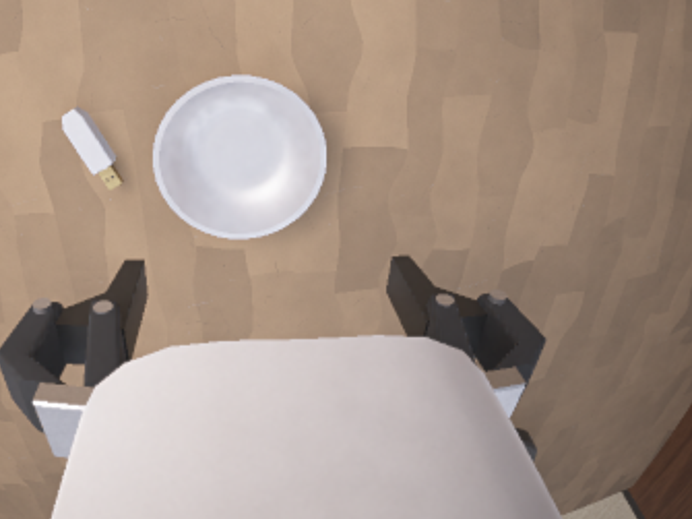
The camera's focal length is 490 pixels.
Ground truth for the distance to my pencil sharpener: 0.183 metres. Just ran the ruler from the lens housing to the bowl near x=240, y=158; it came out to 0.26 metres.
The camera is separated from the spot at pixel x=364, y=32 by 0.242 metres.
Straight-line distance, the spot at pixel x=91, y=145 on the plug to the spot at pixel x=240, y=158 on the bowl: 0.083 metres.
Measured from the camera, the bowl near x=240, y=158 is 0.26 metres away.
